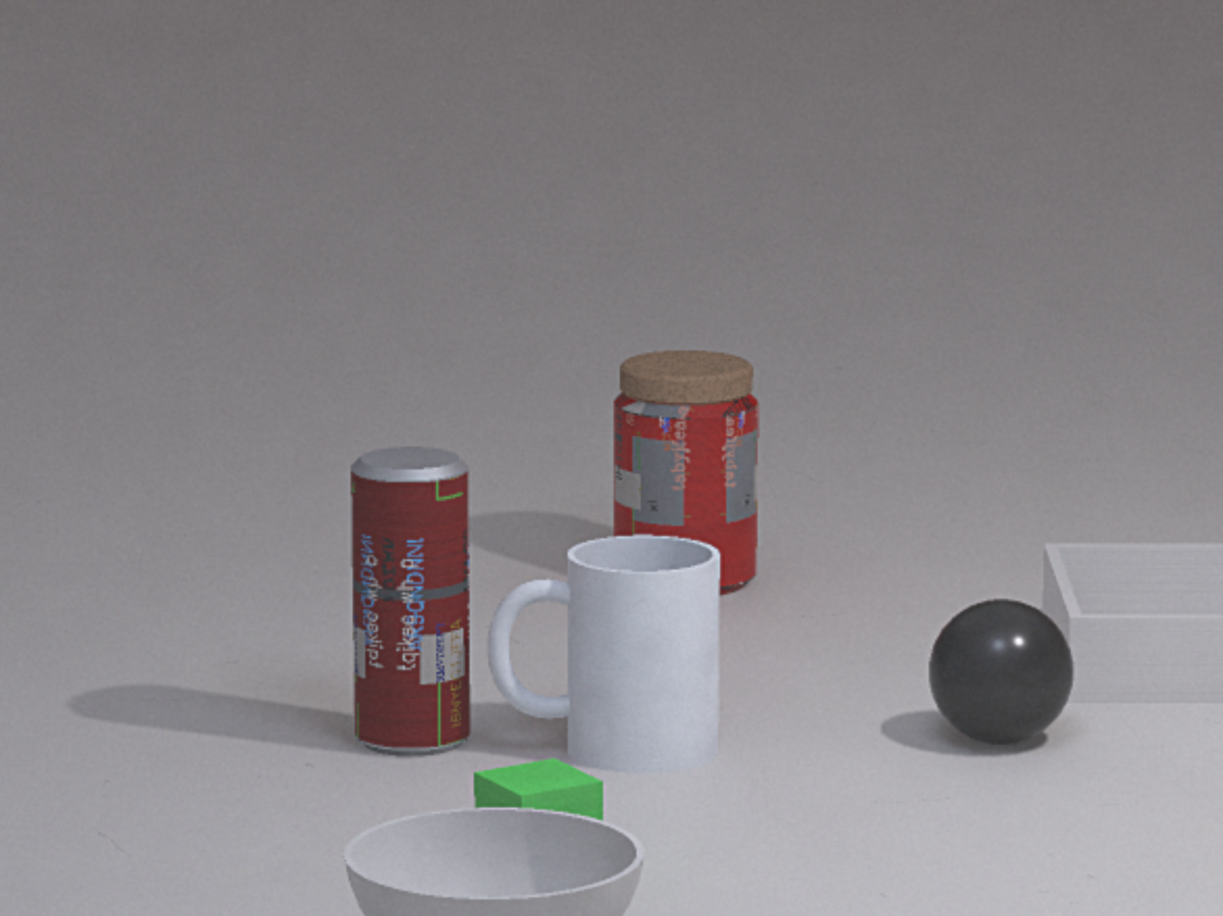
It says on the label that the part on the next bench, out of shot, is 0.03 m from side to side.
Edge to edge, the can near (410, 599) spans 0.05 m.
